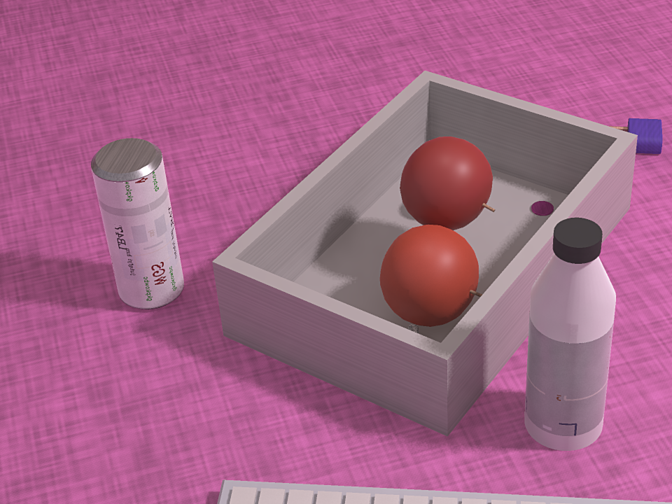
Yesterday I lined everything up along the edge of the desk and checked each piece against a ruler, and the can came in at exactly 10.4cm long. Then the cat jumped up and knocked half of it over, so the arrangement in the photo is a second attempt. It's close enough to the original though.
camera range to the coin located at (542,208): 83cm.
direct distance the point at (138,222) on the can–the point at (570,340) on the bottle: 25.3cm.
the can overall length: 10.4cm.
